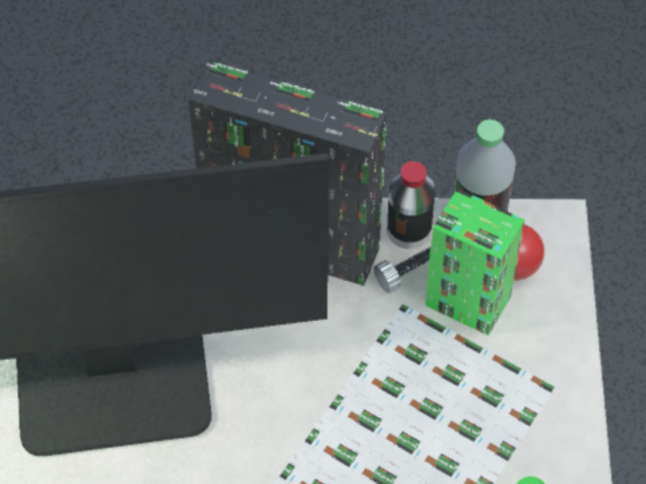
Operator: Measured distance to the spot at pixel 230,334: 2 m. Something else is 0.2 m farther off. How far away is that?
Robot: 2.2 m
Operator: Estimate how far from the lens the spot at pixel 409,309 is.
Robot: 2.02 m
